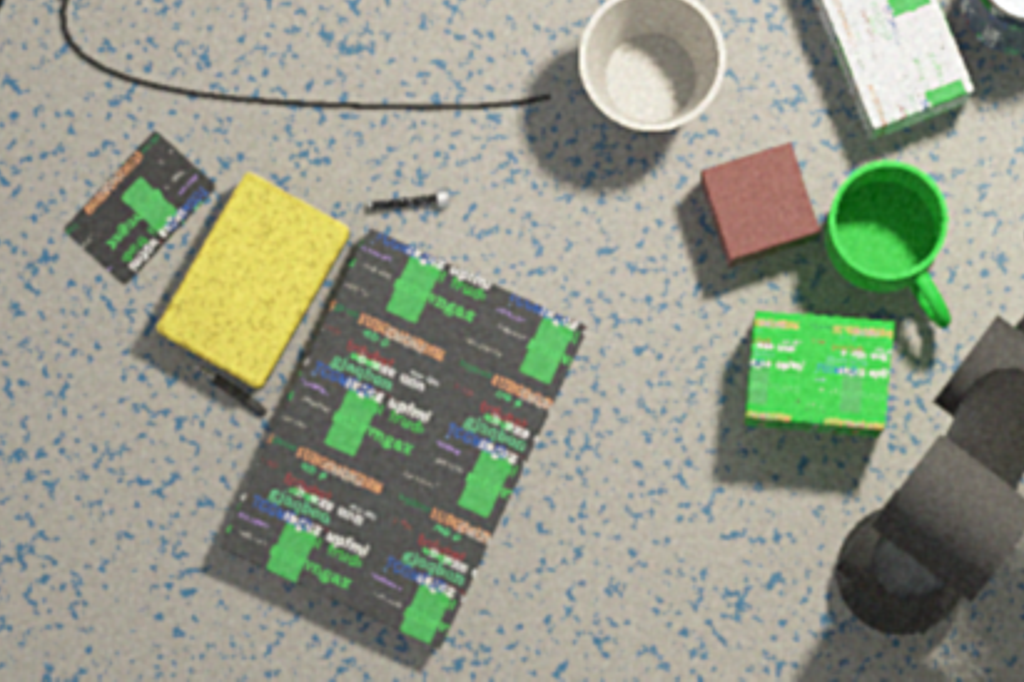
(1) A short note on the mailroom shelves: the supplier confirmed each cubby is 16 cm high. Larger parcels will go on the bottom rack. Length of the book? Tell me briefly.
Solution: Along its longest axis, the book measures 22 cm.
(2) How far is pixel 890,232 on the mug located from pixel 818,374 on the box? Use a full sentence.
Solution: Measured in 3D, the distance from pixel 890,232 on the mug to pixel 818,374 on the box is 13 cm.
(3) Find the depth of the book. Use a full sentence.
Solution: The camera sees the book at a depth of 380 cm.
